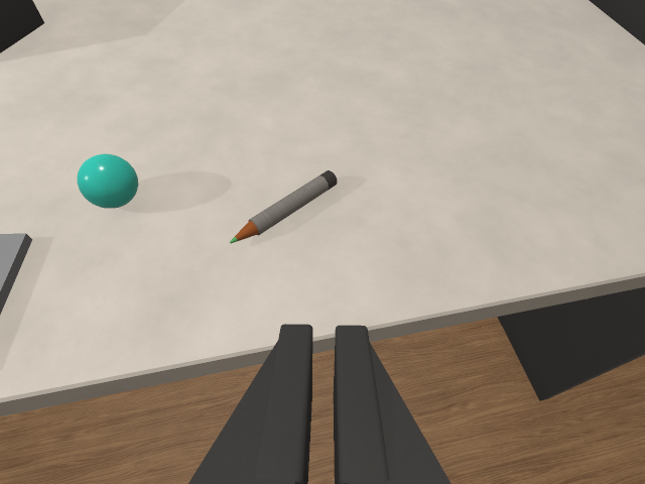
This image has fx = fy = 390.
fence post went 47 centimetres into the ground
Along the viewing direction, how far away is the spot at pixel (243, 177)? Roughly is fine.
Looks like 35 centimetres.

